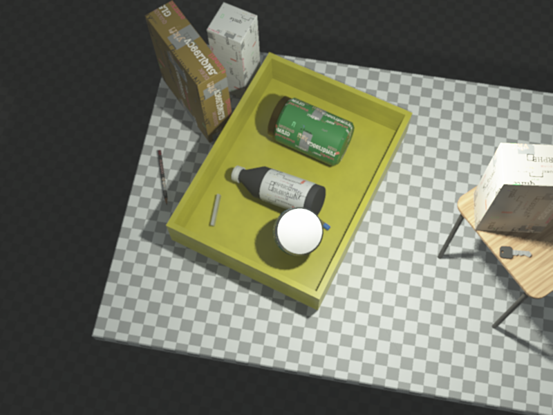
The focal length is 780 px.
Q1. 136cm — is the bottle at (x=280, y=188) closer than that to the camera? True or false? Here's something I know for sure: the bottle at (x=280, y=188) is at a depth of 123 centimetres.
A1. True.

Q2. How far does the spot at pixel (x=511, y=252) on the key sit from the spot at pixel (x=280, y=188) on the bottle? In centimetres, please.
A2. 37.6cm.

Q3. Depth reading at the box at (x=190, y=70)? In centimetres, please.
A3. 117.1cm.

